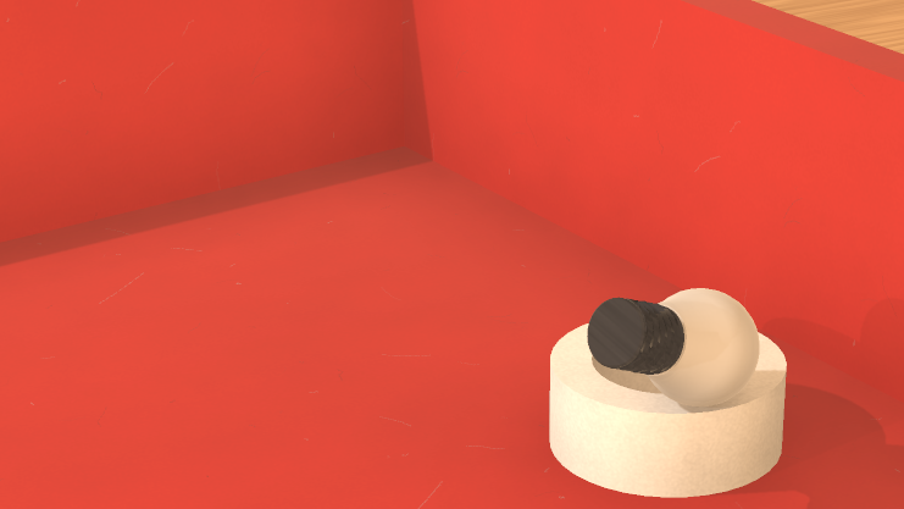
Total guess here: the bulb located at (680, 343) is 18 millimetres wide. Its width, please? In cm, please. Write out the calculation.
Distance: about 44.0 cm
Opposite edges: (653, 384), (701, 288)
Size in pixels = sqrt((701 - 653)^2 + (384 - 288)^2) = 107 px
Focal length: about 2250 px
True size = distance * size in pixels / focal length = 44.0 * 107 / 2250 = 2.1 cm
